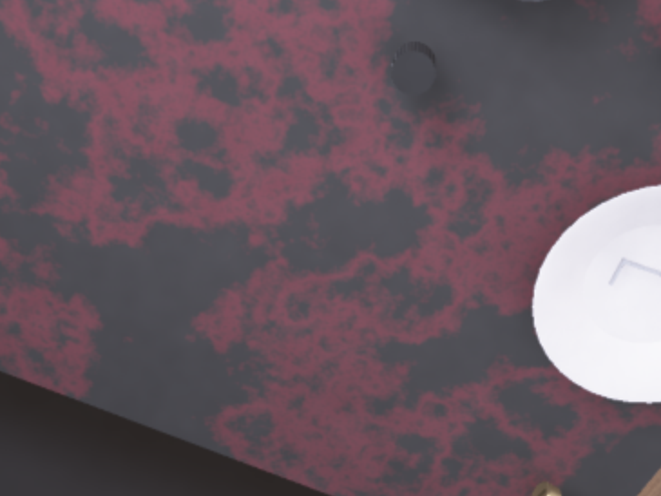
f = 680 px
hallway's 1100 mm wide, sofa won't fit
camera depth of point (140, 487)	622 mm.
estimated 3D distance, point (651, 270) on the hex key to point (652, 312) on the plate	33 mm.
